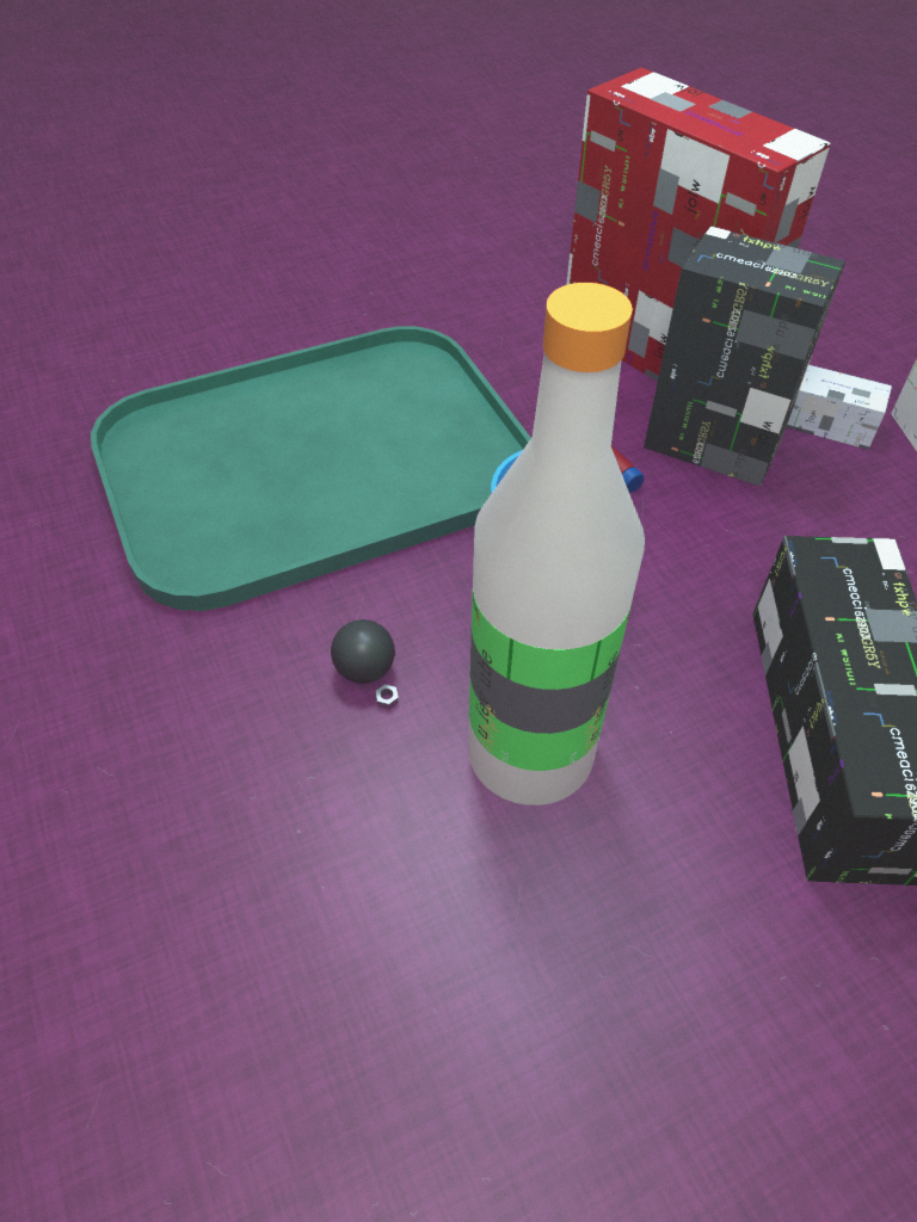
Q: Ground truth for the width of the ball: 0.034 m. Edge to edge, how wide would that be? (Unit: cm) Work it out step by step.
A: Actual span ≈ 3.4 cm (your figure)
No estimate is needed, so the answer is 3.4 cm.
